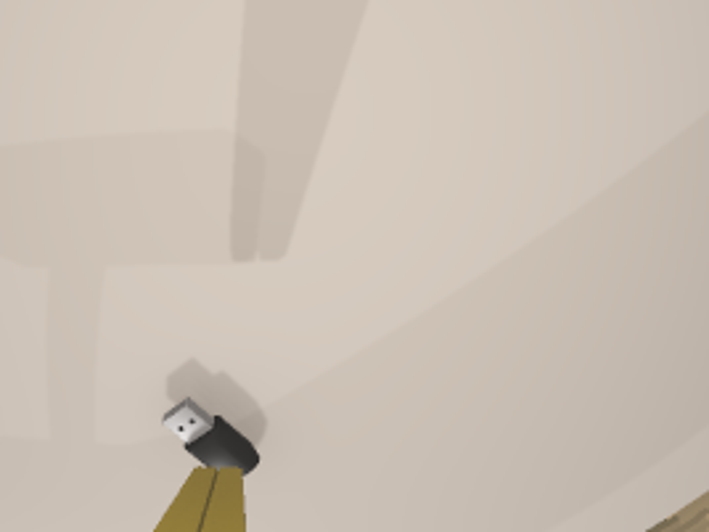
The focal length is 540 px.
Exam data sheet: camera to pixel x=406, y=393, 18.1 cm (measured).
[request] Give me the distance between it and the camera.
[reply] 18.1 cm
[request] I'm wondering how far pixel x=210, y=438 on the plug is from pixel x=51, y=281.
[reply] Approx. 7.4 cm
